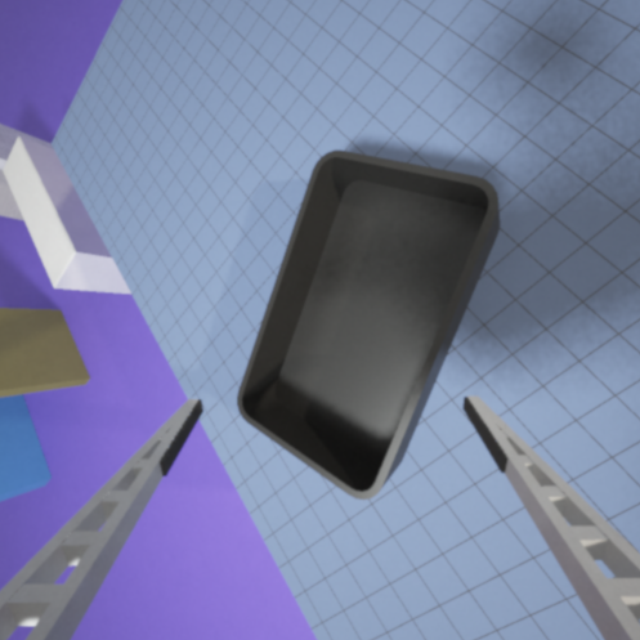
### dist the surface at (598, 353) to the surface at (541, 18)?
About 16.6 cm apart.

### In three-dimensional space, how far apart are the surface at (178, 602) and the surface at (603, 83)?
221.1 cm

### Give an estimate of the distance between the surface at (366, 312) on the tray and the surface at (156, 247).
Around 20.6 cm.

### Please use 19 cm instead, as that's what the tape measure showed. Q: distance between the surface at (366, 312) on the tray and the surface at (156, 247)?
I get 19 cm.

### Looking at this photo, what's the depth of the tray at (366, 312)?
The camera is 18.7 cm from the tray at (366, 312).

